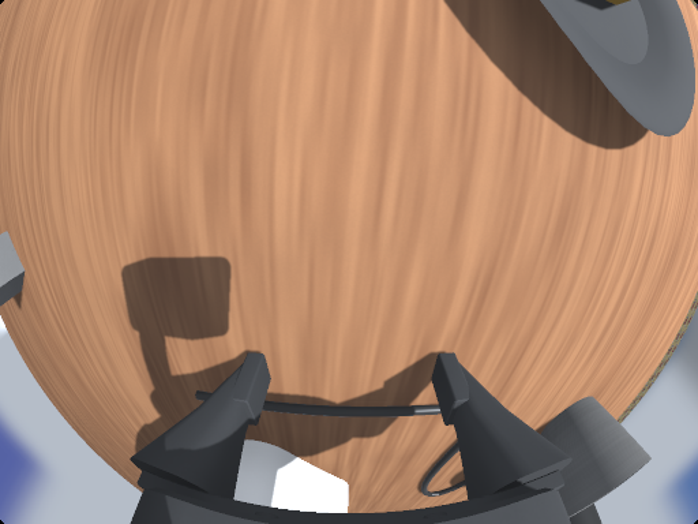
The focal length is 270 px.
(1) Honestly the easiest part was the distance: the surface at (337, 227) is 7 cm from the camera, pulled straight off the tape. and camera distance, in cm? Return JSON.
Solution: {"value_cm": 7}
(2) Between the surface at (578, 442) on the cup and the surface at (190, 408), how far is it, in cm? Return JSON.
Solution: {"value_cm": 21}
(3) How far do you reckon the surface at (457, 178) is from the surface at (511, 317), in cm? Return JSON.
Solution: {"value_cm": 5}
